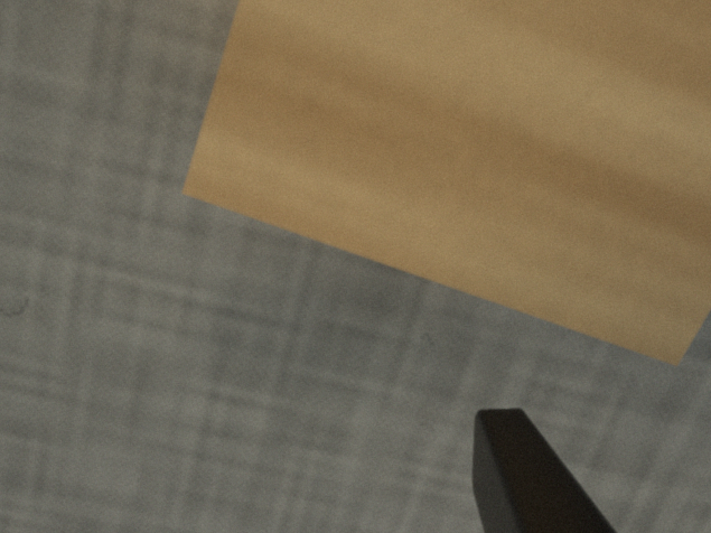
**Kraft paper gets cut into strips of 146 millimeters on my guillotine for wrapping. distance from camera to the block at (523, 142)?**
About 68 millimeters.

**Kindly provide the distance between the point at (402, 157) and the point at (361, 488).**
92 millimeters

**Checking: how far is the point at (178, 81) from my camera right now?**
I'd say 117 millimeters.

